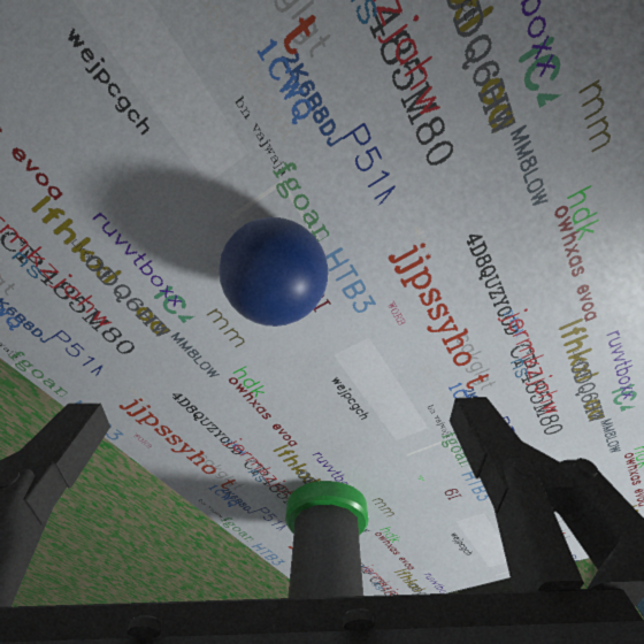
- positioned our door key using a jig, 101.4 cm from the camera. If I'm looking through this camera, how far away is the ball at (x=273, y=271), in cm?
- 18.6 centimetres
